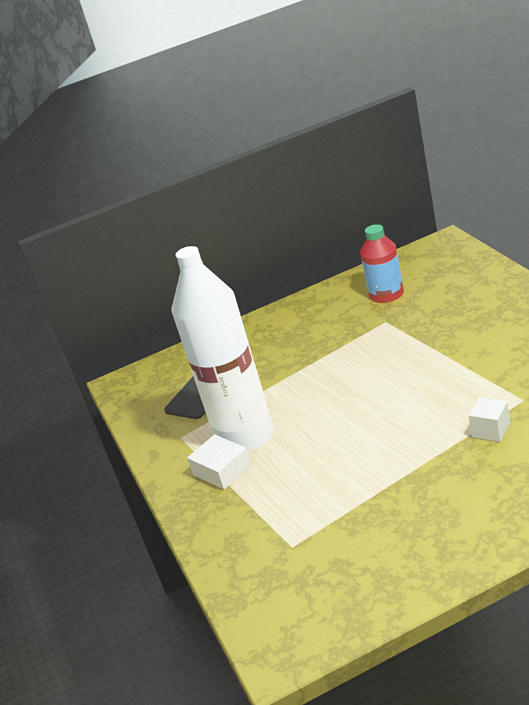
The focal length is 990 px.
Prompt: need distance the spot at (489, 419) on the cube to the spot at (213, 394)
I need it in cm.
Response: Approximately 37.6 centimetres

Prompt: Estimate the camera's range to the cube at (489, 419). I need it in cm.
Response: Approximately 130.2 centimetres

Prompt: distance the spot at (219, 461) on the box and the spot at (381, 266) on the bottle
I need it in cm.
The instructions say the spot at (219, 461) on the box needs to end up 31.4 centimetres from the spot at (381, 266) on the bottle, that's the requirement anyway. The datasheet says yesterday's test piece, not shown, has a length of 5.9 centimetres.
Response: Approximately 47.2 centimetres

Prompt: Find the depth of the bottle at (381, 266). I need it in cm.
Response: Approximately 163.5 centimetres

